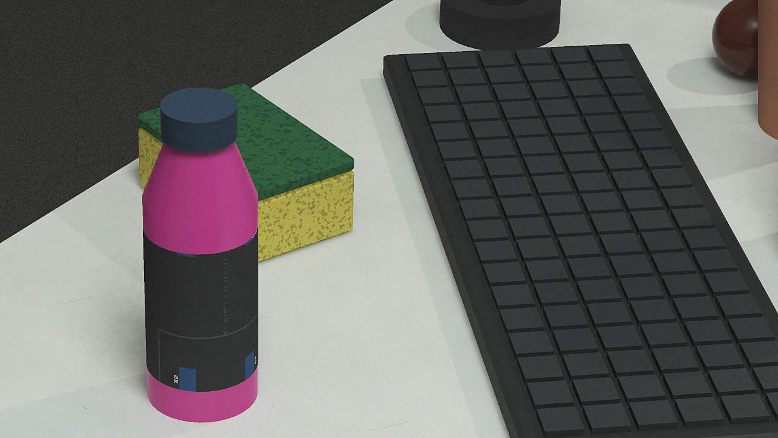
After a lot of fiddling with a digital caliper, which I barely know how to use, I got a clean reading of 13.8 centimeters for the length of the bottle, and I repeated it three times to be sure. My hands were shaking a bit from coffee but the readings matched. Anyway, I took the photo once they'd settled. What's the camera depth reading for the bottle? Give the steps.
Real span = 13.8 cm (given)
Opposite edges: (197, 87), (204, 422)
Apparent span = sqrt((204 - 197)**2 + (422 - 87)**2) = 335 px
Focal length ~ 2530 px
Depth = focal length * real span / apparent span = 2530 * 13.8 / 335 = 104.2 cm
